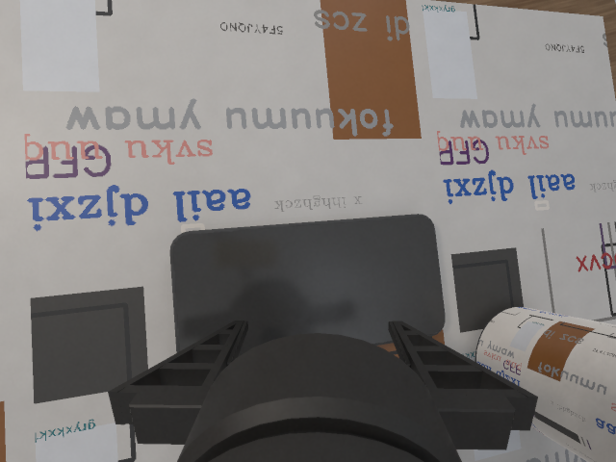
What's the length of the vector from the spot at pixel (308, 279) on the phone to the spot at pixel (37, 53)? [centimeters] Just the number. 18.3
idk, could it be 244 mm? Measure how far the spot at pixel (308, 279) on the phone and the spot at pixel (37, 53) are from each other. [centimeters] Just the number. 18.3
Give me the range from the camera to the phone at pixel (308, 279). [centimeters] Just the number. 16.2
